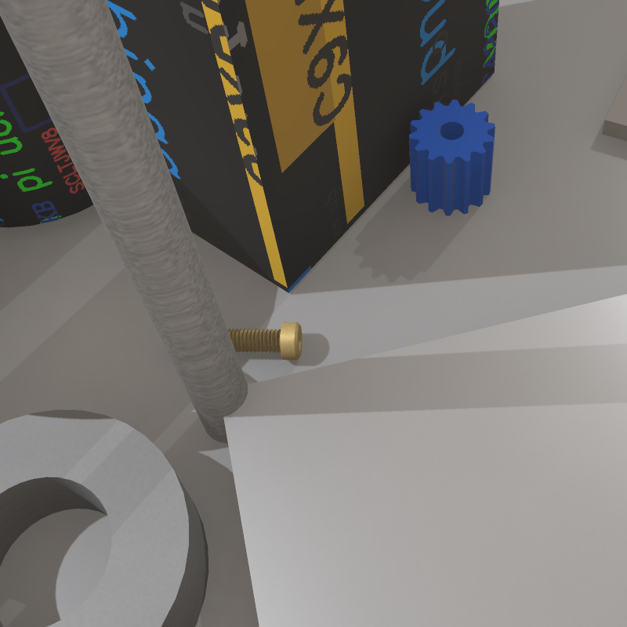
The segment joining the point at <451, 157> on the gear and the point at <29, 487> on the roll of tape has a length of 12.6 centimetres.
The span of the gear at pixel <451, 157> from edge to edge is 2.2 centimetres.
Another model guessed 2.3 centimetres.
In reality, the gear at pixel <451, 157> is 2.2 centimetres wide.
